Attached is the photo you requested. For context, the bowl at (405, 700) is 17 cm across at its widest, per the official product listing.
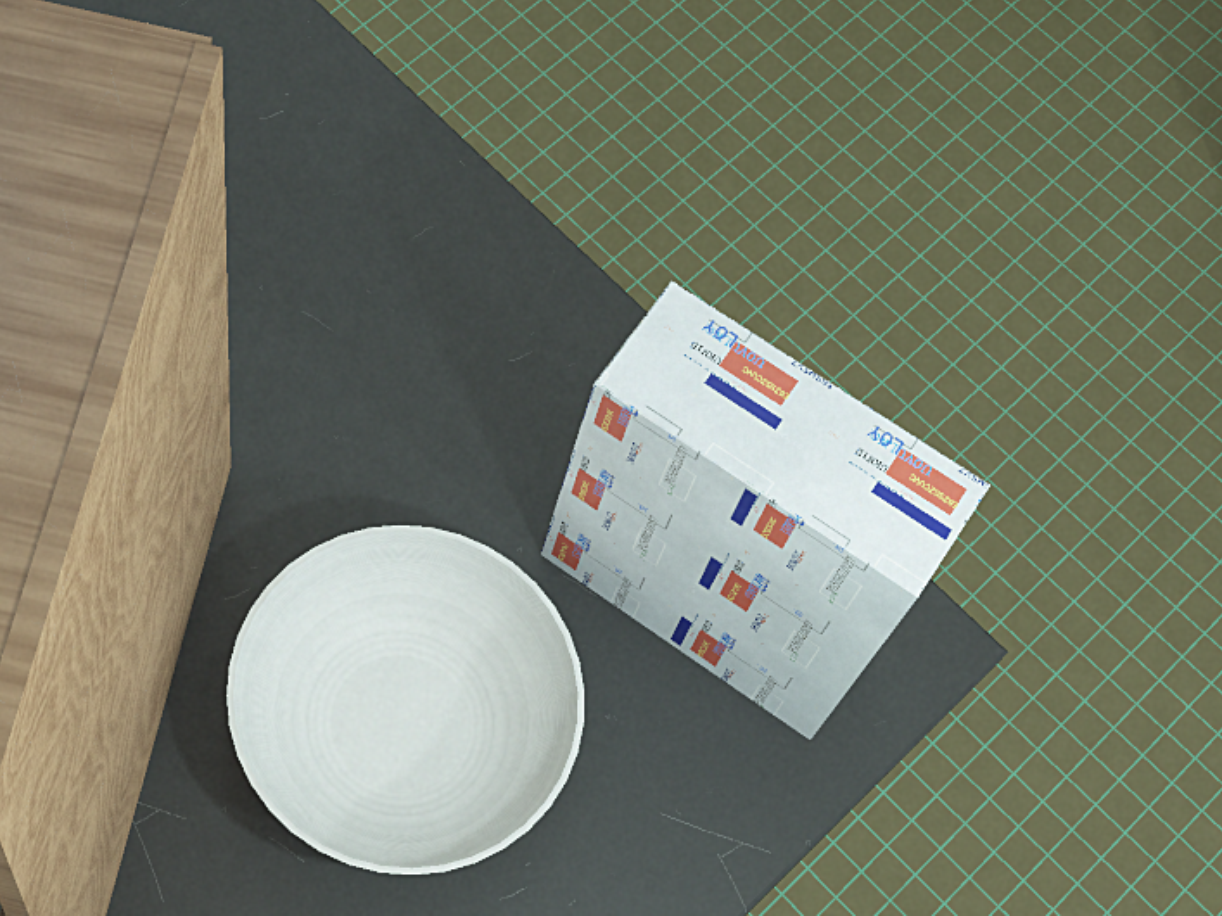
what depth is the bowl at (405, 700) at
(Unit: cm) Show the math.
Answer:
Physical size ≈ 17.0 cm (your figure)
Edges: (227, 699), (583, 699)
Size in pixels = 583 − 227 = 356 px
Focal length ≈ 2350 px
Distance from the camera = focal length × physical size ÷ size in pixels = 2350 × 17.0 ÷ 356 = 112.2 cm
